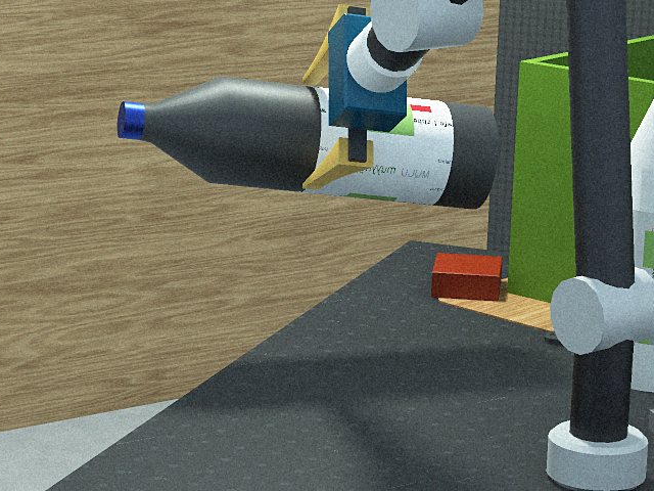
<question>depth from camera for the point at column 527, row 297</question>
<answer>7 feet</answer>
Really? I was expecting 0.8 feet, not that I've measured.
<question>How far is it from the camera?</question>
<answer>7 feet</answer>
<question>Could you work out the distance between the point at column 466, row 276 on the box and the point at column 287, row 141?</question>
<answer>1.1 feet</answer>
